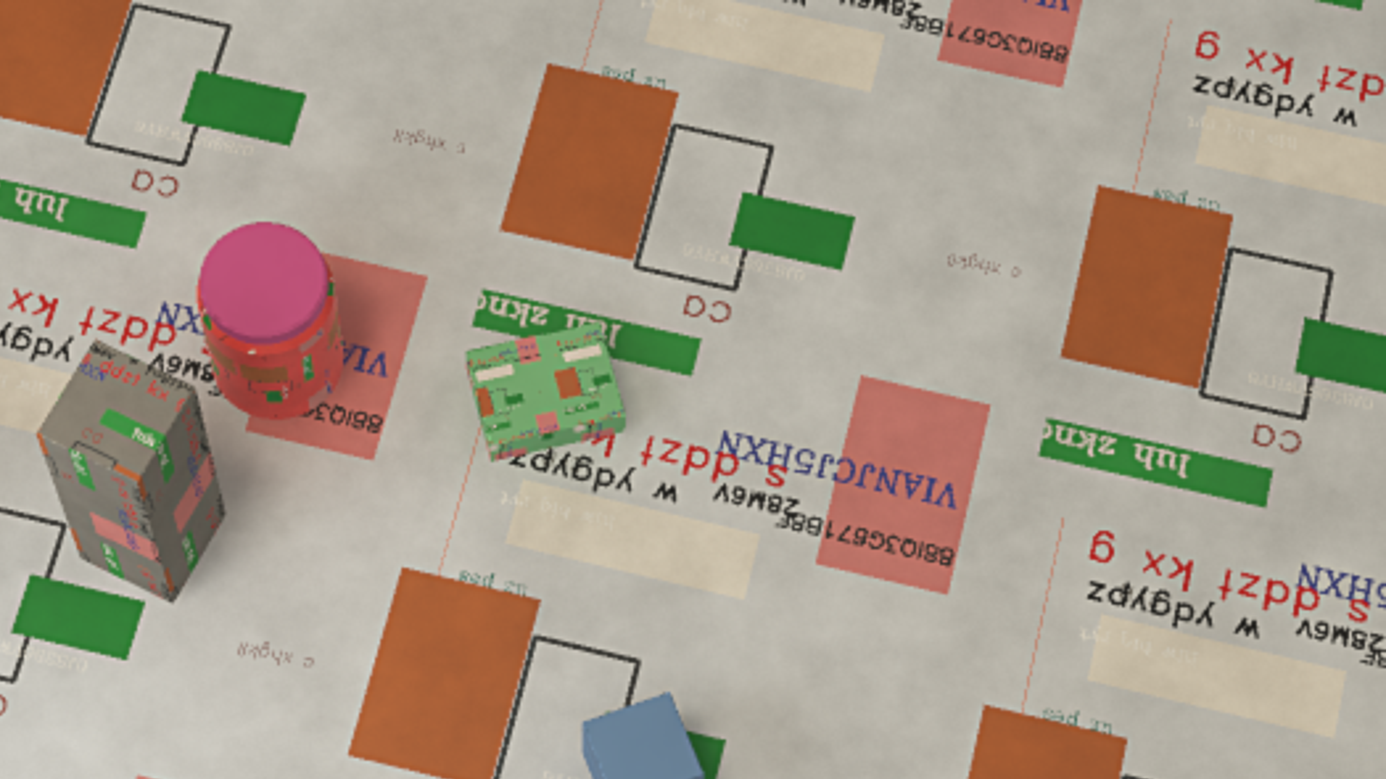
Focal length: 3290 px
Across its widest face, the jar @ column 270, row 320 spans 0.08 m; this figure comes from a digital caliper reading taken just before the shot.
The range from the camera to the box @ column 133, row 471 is 1.86 m.
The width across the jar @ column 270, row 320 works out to 0.08 m.
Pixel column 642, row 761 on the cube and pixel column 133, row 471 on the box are 0.35 m apart.
